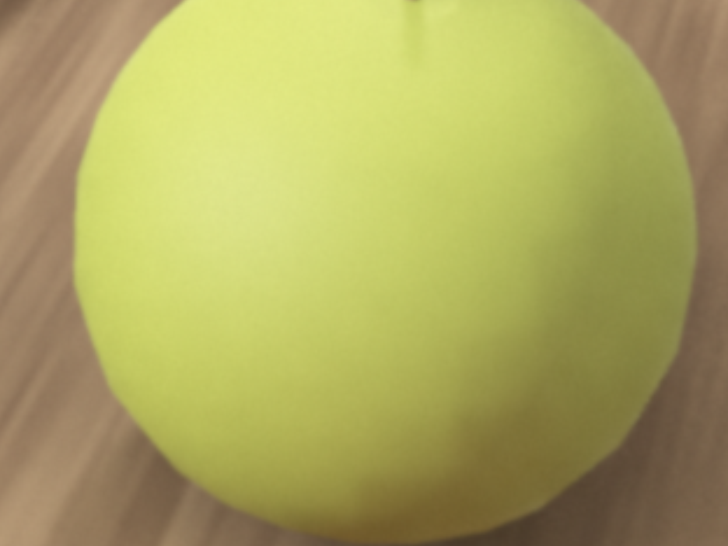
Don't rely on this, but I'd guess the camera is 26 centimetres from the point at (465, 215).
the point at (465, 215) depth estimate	29.1 centimetres.
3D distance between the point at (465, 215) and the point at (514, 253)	0.7 centimetres.
